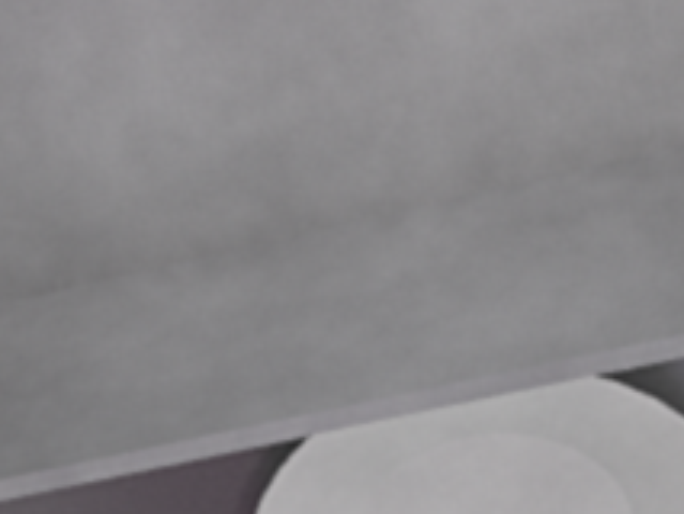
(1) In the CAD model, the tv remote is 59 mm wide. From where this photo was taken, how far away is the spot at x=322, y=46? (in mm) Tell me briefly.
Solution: Maybe 336 mm.
